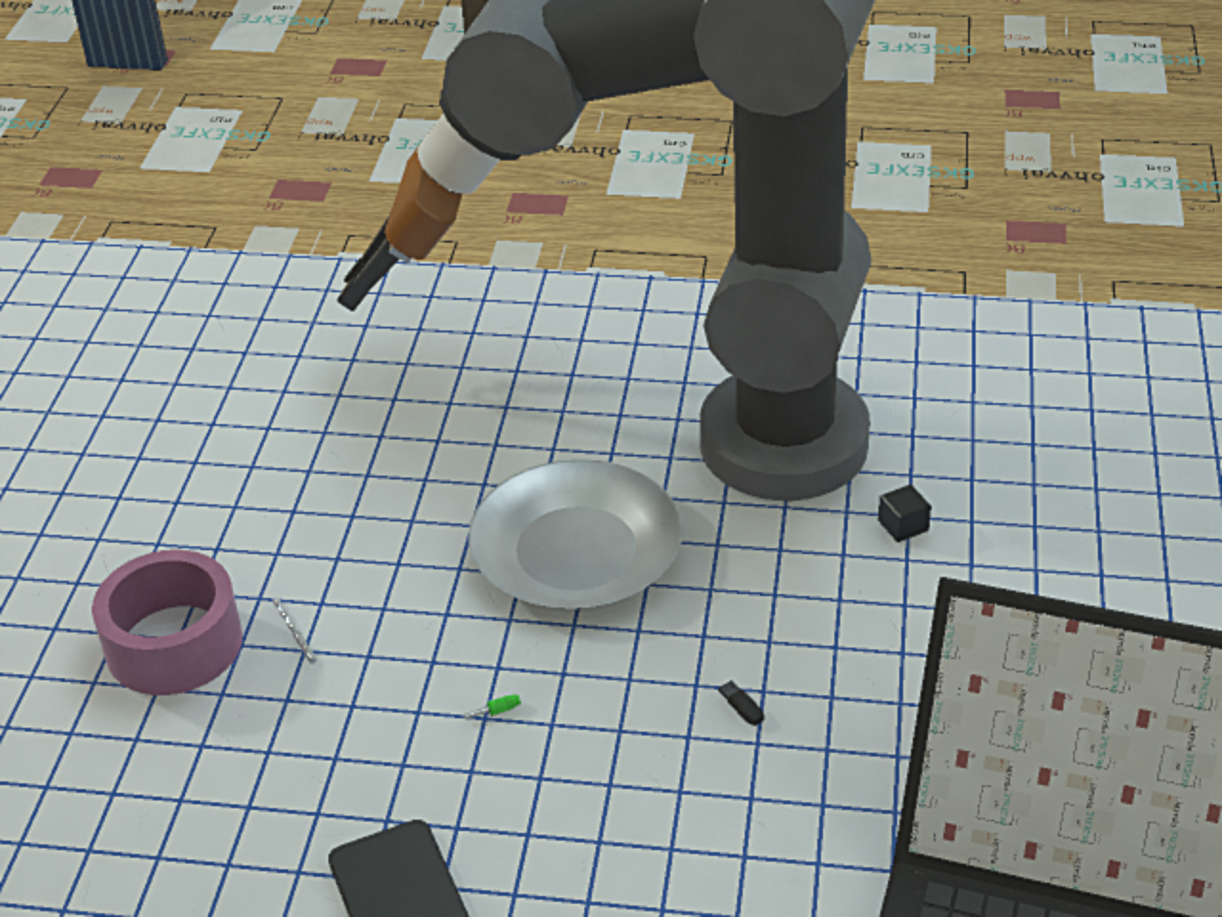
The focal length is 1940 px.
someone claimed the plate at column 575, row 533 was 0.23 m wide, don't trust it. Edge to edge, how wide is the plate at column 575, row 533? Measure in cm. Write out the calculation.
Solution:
Depth ≈ 145.5 cm
Edges: (468, 533), (680, 533)
Size in pixels = 680 - 468 = 212 px
Actual size = depth · size in pixels / focal length = 145.5 · 212 / 1940 = 15.9 cm
